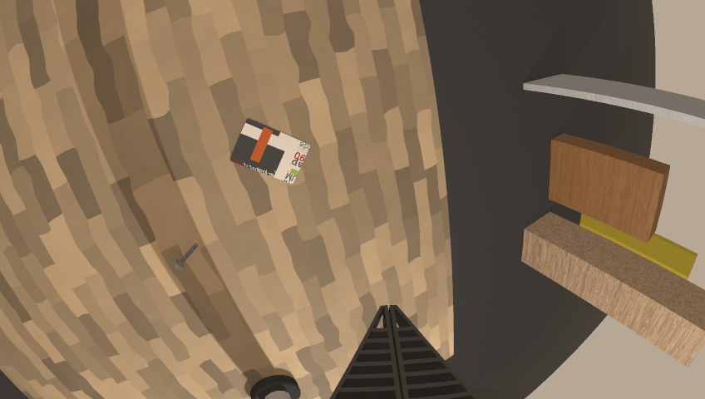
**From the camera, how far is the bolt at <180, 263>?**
~37 centimeters.

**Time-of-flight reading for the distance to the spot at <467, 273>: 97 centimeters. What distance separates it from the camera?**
97 centimeters.

